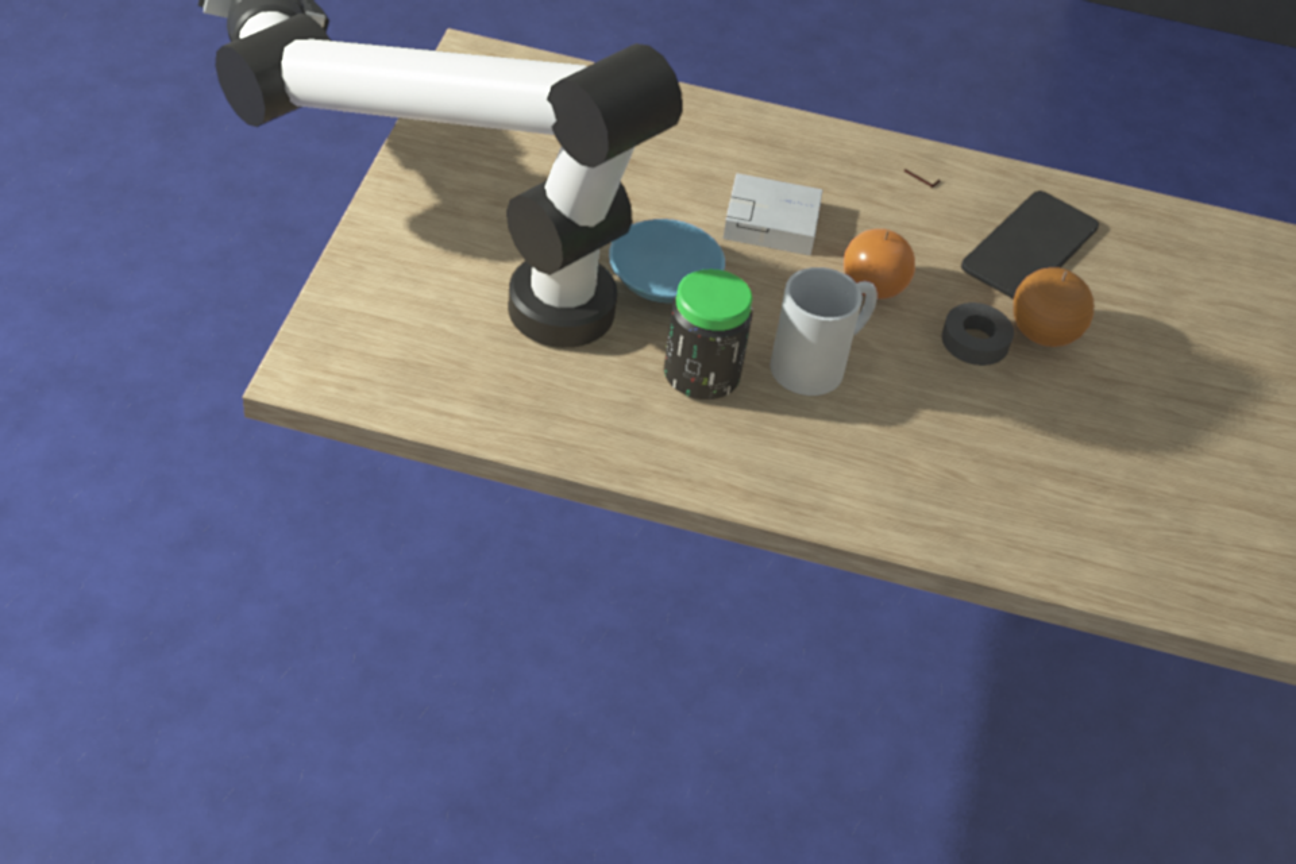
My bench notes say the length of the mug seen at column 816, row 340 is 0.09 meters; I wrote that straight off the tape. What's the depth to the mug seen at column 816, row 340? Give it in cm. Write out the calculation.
Real size = 9.0 cm, as given
Edge pixels: (793, 391), (839, 272)
Size in the image = sqrt((839 - 793)^2 + (391 - 272)^2) = 128 px
Focal length ≈ 1900 px
Depth = focal length * real size / size in the image = 1900 * 9.0 / 128 = 133.6 cm
